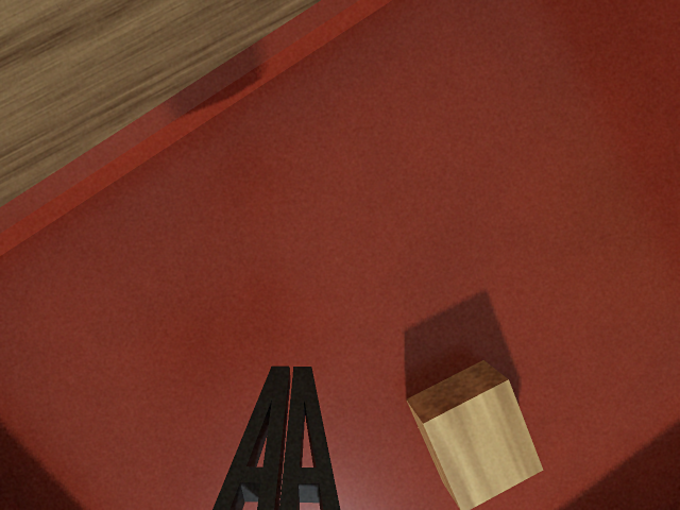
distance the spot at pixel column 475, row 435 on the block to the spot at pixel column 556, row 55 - 14.8 cm
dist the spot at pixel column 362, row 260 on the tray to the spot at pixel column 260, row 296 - 4.1 cm
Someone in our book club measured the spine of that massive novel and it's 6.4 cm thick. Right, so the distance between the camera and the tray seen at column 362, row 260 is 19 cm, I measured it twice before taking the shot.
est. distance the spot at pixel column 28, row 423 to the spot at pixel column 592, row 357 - 22.8 cm
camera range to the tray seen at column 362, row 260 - 19 cm
